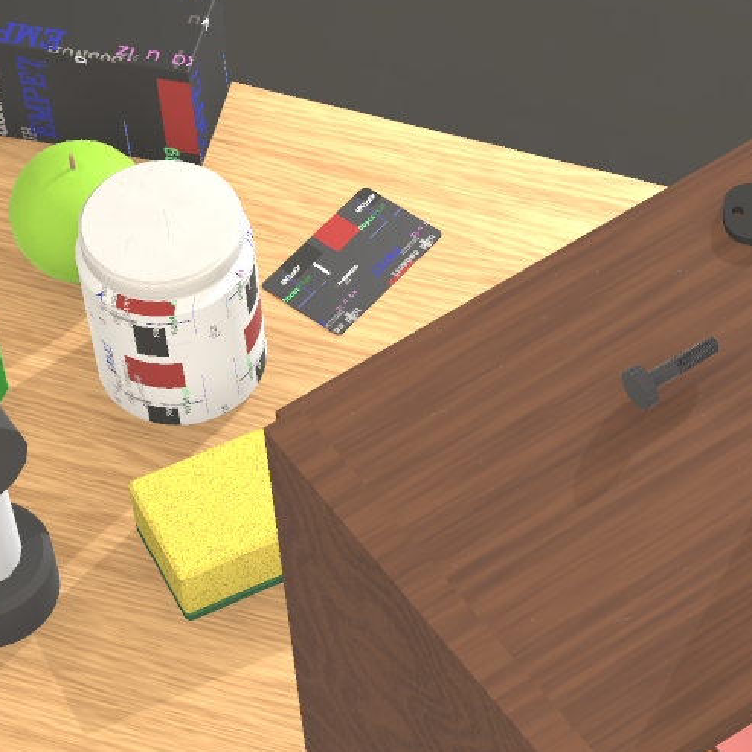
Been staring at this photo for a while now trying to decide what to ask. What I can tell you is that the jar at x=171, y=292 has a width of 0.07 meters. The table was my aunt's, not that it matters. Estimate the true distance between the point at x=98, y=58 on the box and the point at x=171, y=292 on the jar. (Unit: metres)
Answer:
0.16 meters
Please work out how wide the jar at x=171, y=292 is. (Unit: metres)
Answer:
0.07 meters
